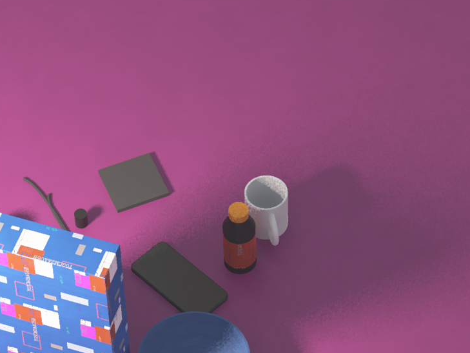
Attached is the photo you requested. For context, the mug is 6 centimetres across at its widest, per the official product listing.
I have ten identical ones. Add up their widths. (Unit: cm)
60 centimetres
